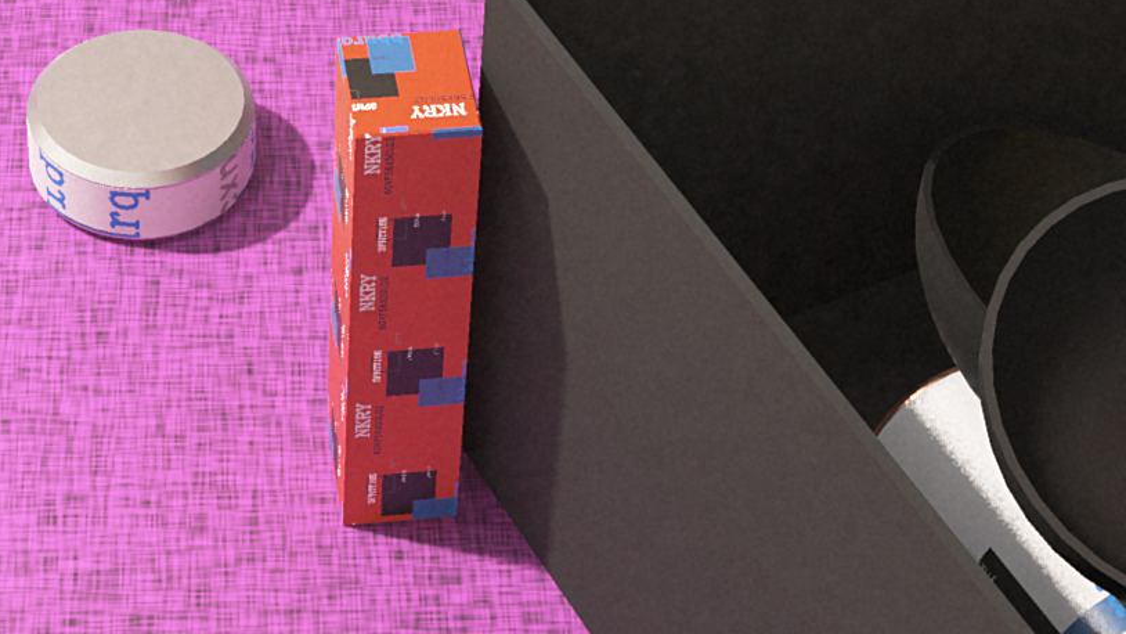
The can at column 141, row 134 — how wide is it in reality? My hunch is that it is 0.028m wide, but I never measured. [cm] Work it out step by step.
Depth ≈ 125.6 cm
Endpoints: (28, 134), (253, 134)
Size in the image = 253 - 28 = 225 px
Focal length ≈ 3390 px
True size = depth × size in the image / focal length = 125.6 × 225 / 3390 = 8.3 cm
